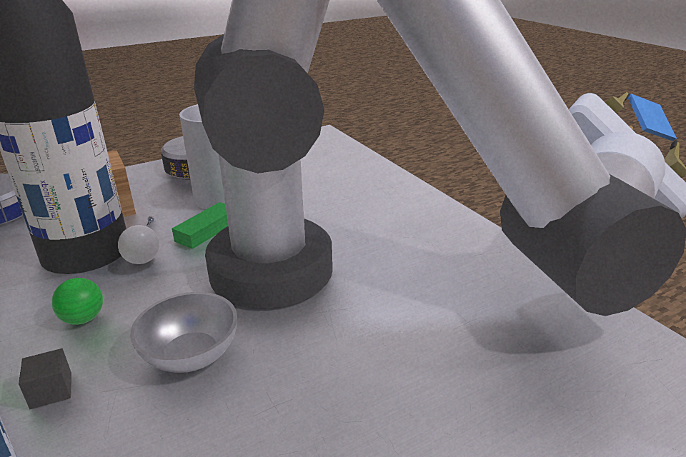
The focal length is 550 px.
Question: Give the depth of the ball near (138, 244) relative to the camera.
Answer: 529 millimeters

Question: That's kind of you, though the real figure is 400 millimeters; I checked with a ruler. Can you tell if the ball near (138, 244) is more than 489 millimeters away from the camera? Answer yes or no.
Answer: no

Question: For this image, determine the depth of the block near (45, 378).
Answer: 290 millimeters

